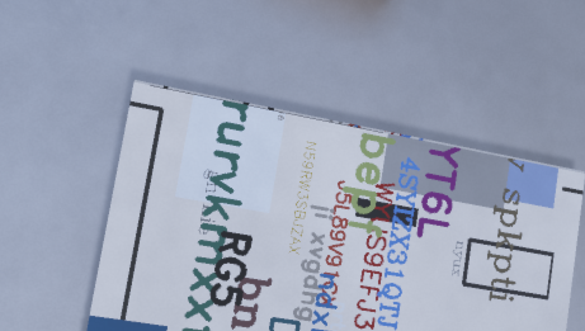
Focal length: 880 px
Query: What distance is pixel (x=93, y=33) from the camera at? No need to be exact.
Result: 0.32 m
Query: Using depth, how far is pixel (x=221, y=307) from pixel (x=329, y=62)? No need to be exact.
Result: 0.1 m
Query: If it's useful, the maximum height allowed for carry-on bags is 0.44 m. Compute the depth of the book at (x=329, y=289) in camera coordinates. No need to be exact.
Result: 0.31 m
